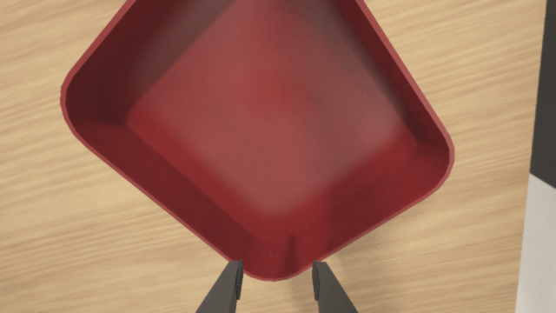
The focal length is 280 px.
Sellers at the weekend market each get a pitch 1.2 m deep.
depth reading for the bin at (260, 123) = 0.26 m
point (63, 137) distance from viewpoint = 0.27 m
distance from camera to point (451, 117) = 0.26 m
